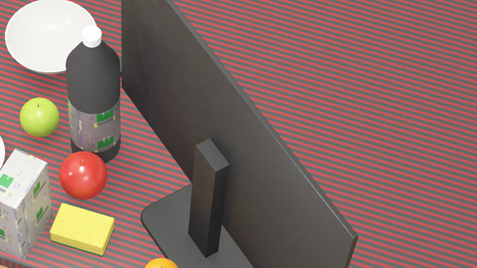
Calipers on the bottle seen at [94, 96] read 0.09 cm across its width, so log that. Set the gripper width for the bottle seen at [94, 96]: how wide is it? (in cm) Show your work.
0.09 cm can't be right, so I'll go by the picture.
Distance from the camera ≈ 207.4 cm
Endpoints: (67, 95), (120, 94)
Apparent size = sqrt((120 - 67)^2 + (95 - 94)^2) = 53 px
Focal length ≈ 1270 px
Real size = distance from the camera * apparent size / focal length = 207.4 * 53 / 1270 = 8.7 cm
